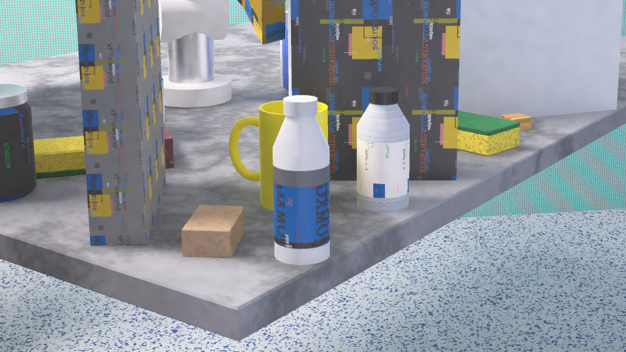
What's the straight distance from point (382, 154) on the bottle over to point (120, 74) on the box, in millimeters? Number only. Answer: 279
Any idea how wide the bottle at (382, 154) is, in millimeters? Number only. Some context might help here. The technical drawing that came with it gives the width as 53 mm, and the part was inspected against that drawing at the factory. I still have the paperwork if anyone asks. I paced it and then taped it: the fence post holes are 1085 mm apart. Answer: 53
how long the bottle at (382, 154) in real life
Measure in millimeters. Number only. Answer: 127
